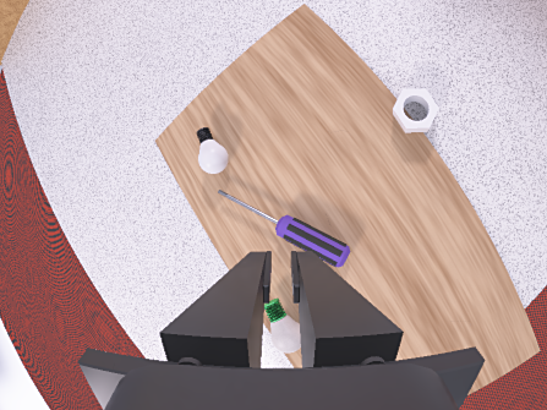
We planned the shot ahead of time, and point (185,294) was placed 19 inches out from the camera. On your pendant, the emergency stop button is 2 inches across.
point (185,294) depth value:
19 inches.
